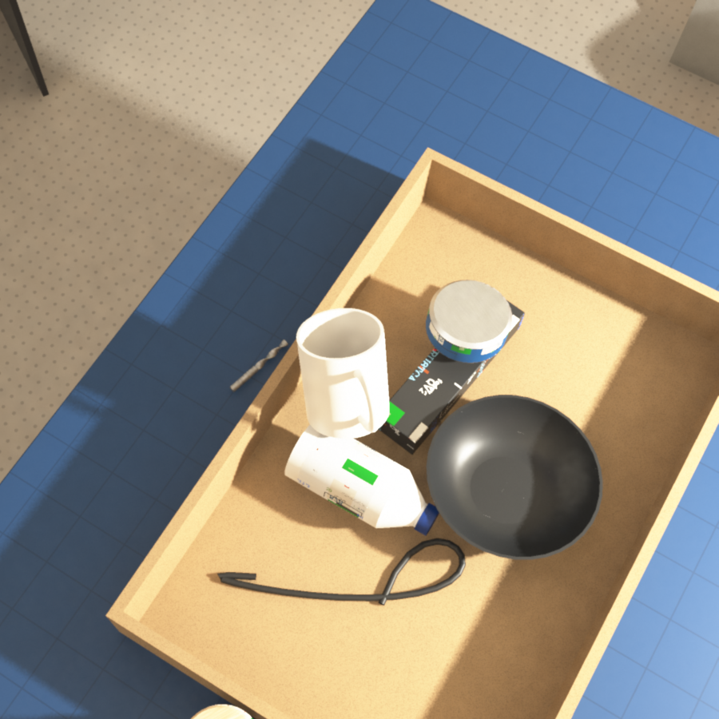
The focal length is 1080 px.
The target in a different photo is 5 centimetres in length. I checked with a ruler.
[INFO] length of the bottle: 15 centimetres
